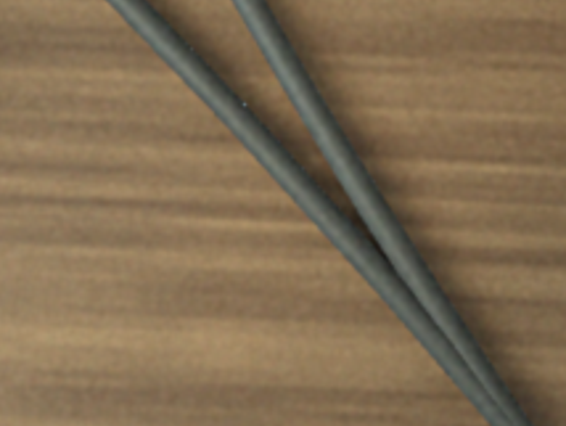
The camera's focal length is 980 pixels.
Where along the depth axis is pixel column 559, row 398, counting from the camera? 18.7 centimeters, roughly.
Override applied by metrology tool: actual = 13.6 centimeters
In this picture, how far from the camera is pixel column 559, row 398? 13.6 centimeters, going by the figure you gave.
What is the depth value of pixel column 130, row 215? The depth is 13.2 centimeters.
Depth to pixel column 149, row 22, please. 12.8 centimeters from the camera.
